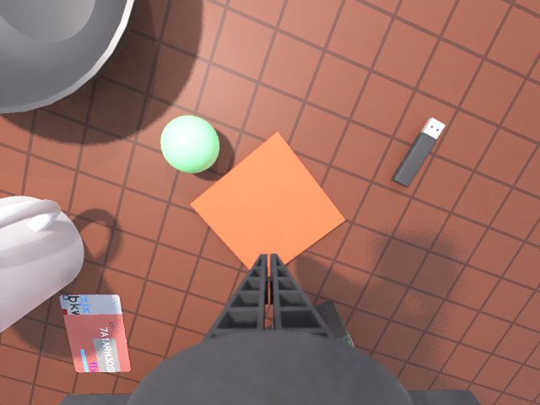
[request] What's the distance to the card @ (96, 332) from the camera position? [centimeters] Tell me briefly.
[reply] Somewhere near 23.8 cm.
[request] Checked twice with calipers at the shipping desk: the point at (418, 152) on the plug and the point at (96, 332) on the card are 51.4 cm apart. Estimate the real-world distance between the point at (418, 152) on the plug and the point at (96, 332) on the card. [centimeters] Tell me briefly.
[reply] The stated value is 51.4 cm.
